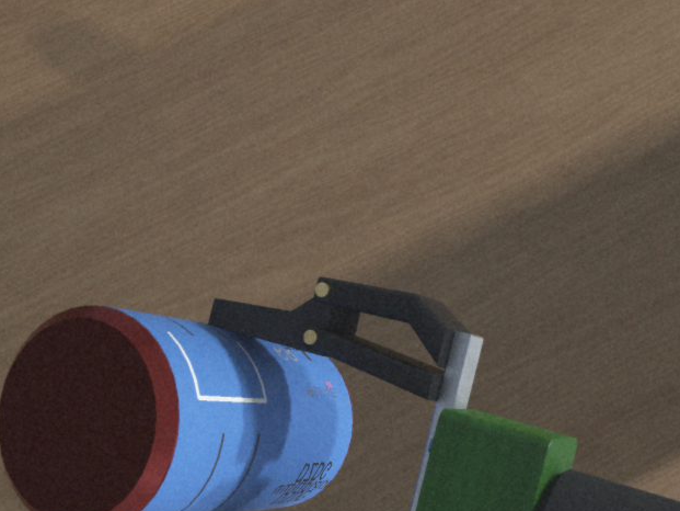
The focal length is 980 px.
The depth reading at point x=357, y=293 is 30 centimeters.
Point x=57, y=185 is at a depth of 139 centimeters.
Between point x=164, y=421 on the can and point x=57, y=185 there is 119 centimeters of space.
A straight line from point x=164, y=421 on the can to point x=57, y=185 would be 119 centimeters long.
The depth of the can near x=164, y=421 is 27 centimeters.
